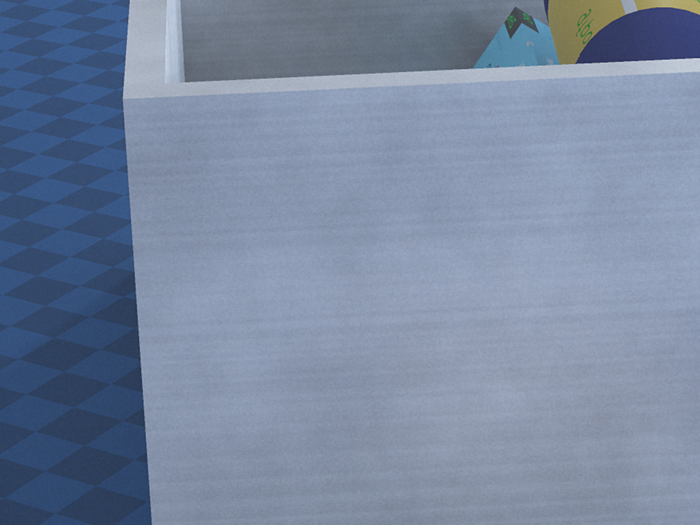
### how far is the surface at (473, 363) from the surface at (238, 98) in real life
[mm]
105 mm

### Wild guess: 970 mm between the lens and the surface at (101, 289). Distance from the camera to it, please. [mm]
997 mm

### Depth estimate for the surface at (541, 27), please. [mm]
966 mm

